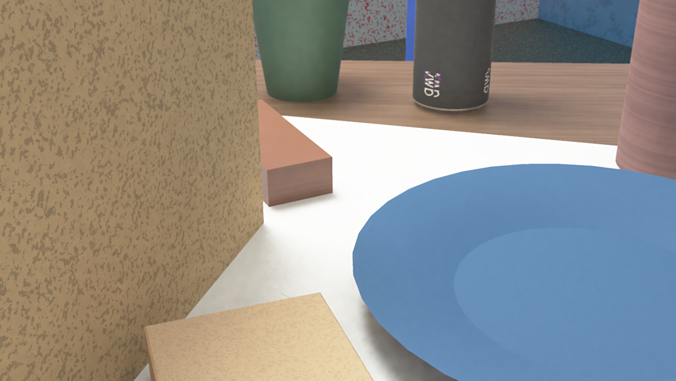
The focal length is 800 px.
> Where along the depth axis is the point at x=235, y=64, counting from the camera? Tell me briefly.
0.345 metres or so.
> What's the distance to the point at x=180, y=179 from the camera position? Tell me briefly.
Approximately 0.309 metres.
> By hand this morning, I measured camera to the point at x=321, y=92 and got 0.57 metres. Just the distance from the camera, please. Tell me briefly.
From what you told me, 0.57 metres.
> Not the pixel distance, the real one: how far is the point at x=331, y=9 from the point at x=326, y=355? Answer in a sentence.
It comes to 0.325 metres.
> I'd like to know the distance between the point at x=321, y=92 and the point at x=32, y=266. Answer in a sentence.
I get 0.363 metres.
